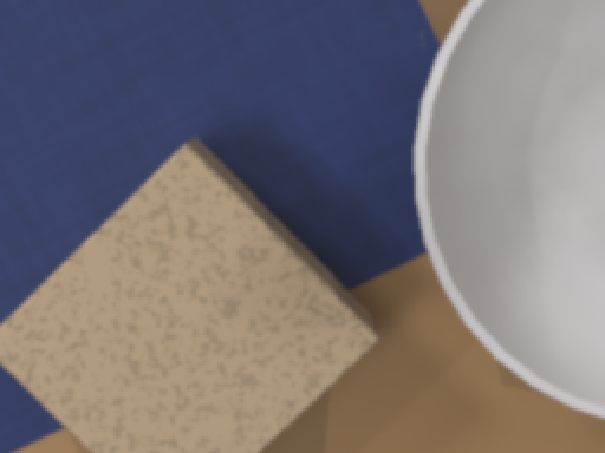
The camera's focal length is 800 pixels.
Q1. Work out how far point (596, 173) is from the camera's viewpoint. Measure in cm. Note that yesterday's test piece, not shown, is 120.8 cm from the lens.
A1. 26.1

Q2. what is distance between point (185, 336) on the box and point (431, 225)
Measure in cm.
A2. 7.8

